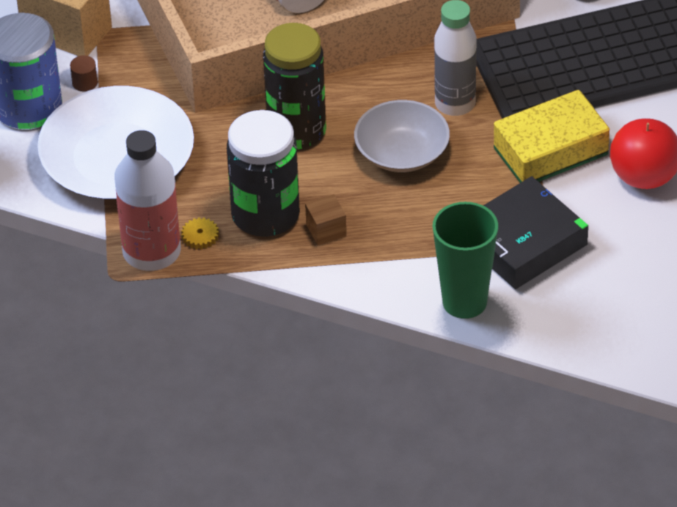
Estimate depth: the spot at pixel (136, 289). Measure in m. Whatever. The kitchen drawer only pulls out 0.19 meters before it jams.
4.48 meters
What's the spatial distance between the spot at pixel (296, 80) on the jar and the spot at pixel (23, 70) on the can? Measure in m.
0.29 meters
